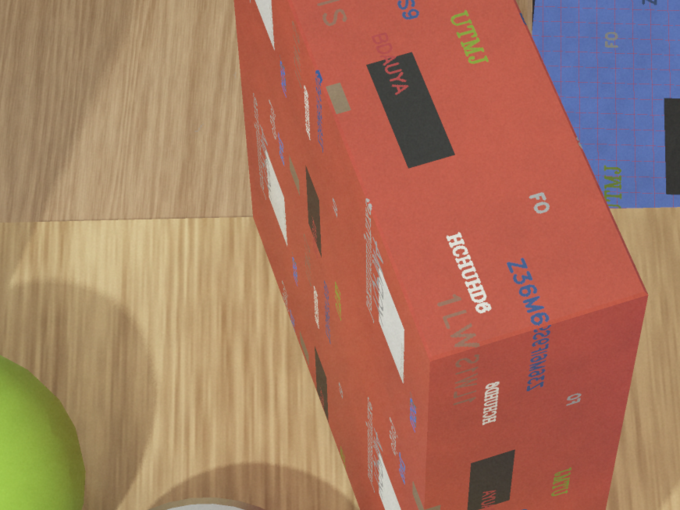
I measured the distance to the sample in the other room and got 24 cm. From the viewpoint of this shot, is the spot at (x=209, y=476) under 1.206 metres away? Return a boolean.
True
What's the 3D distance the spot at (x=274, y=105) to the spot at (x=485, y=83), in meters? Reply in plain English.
Straight-line distance, the spot at (x=274, y=105) to the spot at (x=485, y=83): 0.112 metres.
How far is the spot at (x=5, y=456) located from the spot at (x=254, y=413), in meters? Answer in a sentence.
From the spot at (x=5, y=456) to the spot at (x=254, y=413) it is 0.112 metres.
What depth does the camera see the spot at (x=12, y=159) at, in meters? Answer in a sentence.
The scene depth at the spot at (x=12, y=159) is 0.875 metres.
